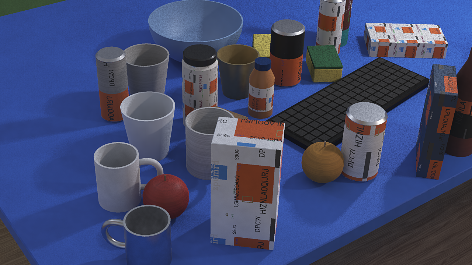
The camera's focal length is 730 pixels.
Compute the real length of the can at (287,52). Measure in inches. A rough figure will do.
~5 inches

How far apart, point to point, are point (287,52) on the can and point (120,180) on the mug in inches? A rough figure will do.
~18 inches

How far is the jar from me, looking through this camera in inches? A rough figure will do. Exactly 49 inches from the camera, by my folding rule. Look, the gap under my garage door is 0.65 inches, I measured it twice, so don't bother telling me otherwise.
49 inches

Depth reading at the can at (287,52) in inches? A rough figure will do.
~55 inches

